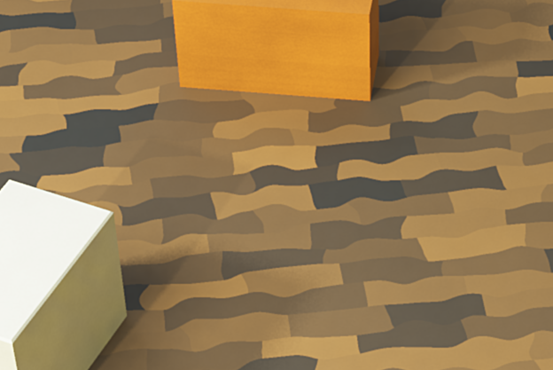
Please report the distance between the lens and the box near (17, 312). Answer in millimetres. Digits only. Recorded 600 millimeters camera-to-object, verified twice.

600

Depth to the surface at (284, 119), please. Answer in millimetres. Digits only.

733

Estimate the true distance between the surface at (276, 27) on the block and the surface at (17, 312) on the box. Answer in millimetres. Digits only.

172

